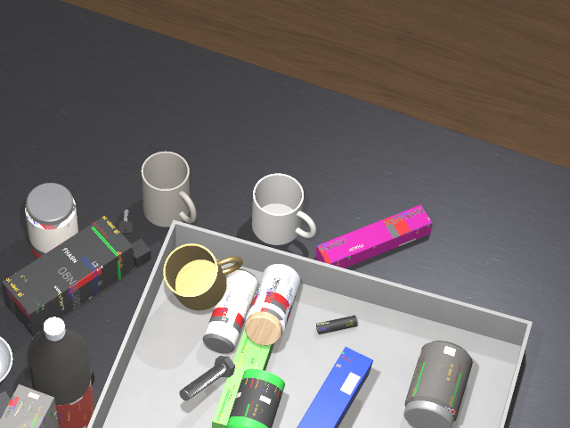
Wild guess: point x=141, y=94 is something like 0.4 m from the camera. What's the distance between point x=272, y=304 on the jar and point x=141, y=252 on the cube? 0.27 m
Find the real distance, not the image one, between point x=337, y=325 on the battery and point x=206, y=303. 0.22 m
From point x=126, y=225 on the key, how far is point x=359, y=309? 0.42 m
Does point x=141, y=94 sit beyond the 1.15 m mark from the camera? yes
